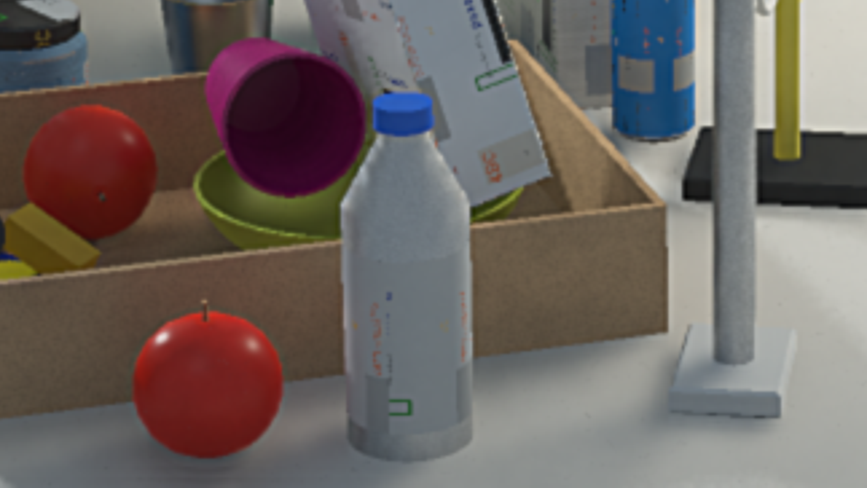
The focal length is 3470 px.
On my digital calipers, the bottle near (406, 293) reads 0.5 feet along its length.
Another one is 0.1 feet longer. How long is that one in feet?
0.6
